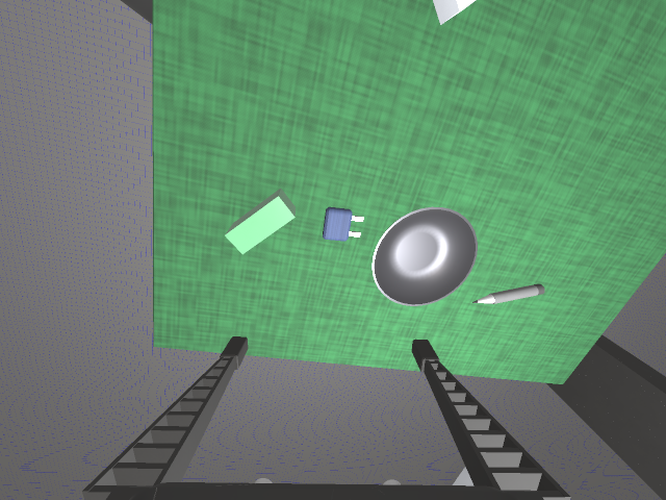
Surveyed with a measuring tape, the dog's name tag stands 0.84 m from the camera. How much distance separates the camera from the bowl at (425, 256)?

about 0.393 m

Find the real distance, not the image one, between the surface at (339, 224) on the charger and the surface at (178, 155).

about 0.205 m

